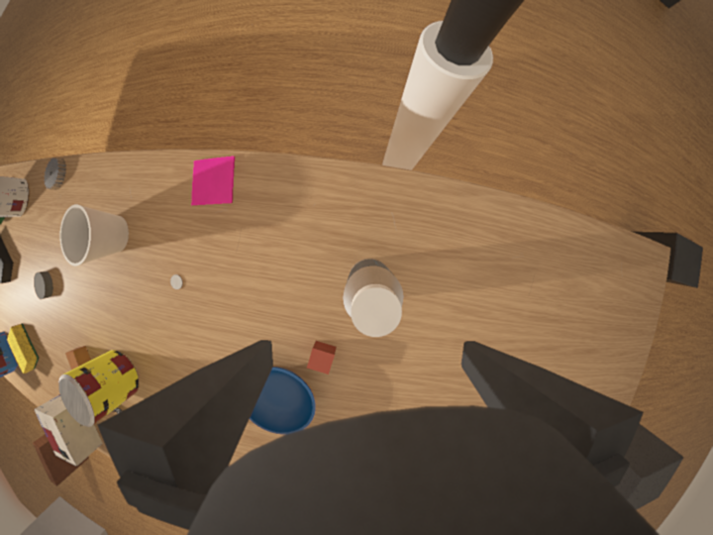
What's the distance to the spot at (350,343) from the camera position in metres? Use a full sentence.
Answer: Seen from the camera, the spot at (350,343) lies at a depth of 0.32 m.
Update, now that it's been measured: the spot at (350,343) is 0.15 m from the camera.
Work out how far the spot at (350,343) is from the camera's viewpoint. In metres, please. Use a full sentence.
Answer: In camera coordinates, the spot at (350,343) has a depth of 0.15 m.
